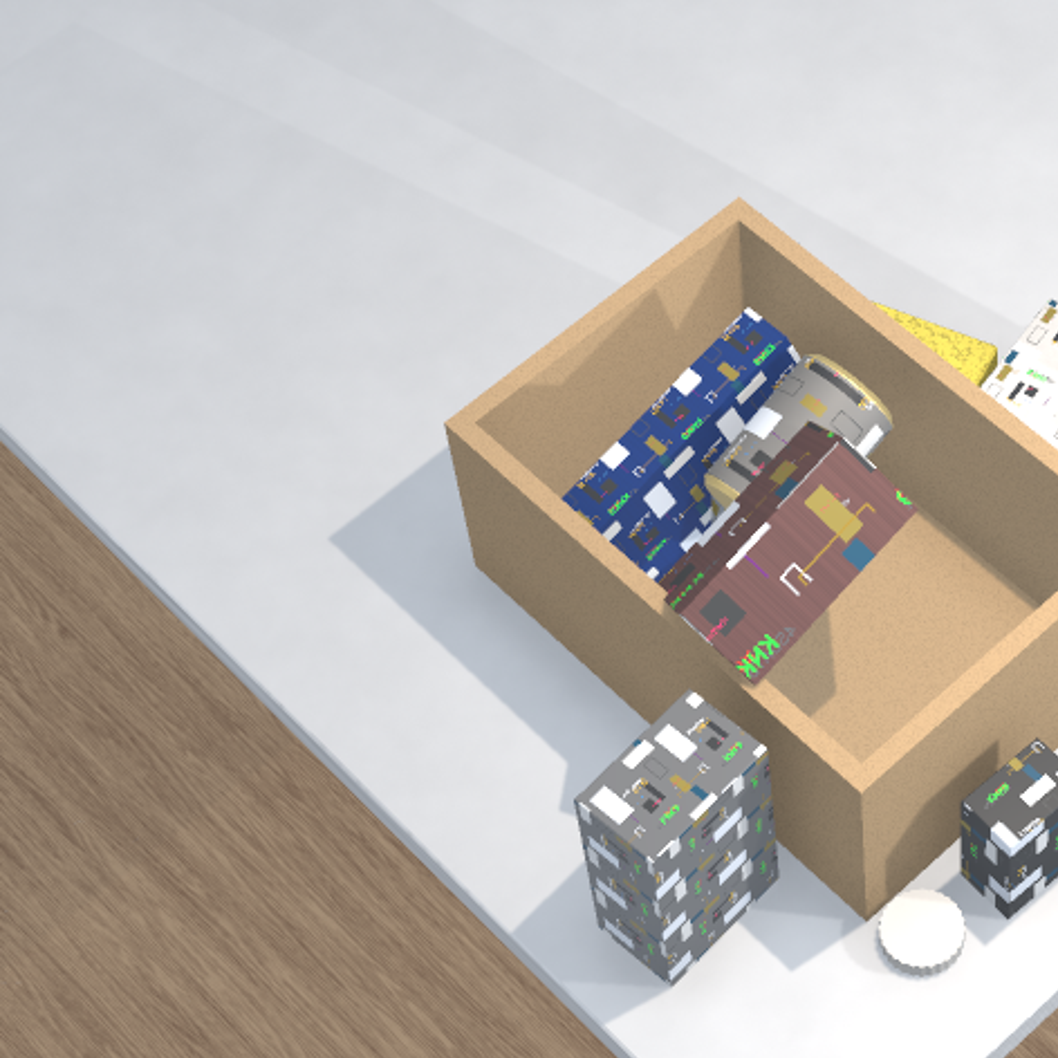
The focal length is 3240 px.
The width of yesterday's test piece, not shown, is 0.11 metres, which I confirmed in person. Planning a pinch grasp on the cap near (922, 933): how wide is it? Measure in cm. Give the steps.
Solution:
Depth ≈ 202.7 cm
Edge pixels: (879, 933), (964, 933)
Apparent span = 964 - 879 = 85 px
True span = depth · apparent span / focal length = 202.7 · 85 / 3240 = 5.3 cm
